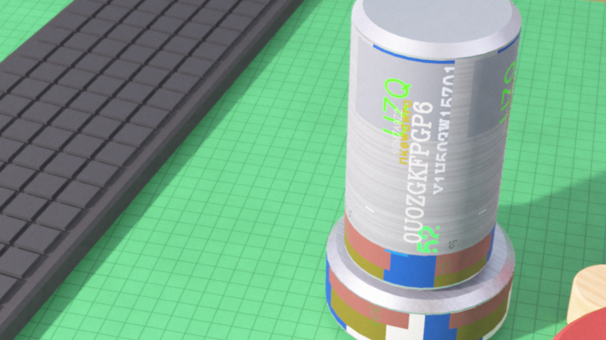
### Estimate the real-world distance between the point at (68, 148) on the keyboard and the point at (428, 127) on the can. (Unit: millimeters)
~241 mm.

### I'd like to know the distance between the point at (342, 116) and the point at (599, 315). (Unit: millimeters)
~366 mm.

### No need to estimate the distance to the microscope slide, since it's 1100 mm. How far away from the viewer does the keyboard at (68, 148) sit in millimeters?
~638 mm.

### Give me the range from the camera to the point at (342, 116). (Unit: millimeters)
~695 mm.

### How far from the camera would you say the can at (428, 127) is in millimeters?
~468 mm.

